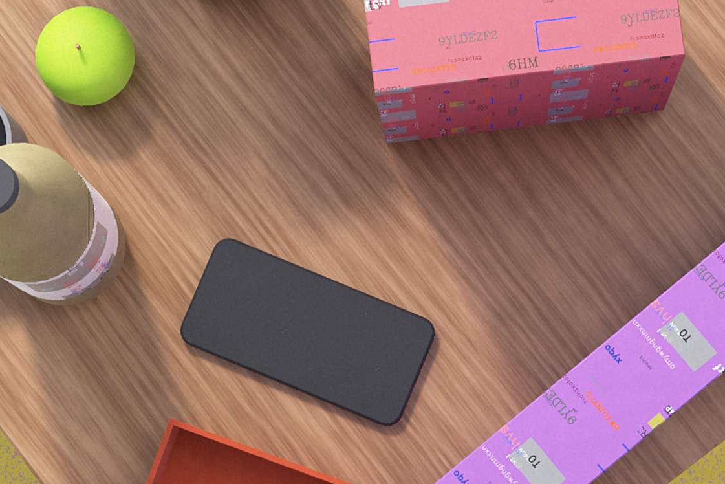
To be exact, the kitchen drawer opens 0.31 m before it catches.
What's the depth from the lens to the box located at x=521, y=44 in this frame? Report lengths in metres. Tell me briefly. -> About 1.66 m.
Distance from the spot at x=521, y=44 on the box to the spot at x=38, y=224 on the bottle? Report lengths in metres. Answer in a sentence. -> I get 0.29 m.
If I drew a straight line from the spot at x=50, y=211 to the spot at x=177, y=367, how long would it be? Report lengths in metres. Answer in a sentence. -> I'd say 0.24 m.
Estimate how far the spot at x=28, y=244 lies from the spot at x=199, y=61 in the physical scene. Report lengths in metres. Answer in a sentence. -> The distance is about 0.27 m.
